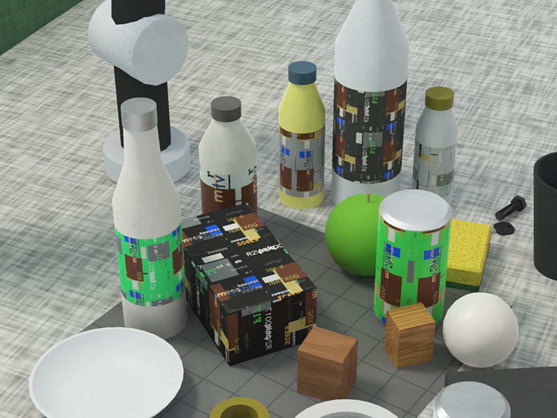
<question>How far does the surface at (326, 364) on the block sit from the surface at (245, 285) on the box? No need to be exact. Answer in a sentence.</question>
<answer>I get 4 inches.</answer>
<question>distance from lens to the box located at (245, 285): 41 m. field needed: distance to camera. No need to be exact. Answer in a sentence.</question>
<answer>That 41 m doesn't fit this picture. I'd estimate 41 inches.</answer>
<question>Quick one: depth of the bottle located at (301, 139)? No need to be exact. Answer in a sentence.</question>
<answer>Its depth is about 47 inches.</answer>
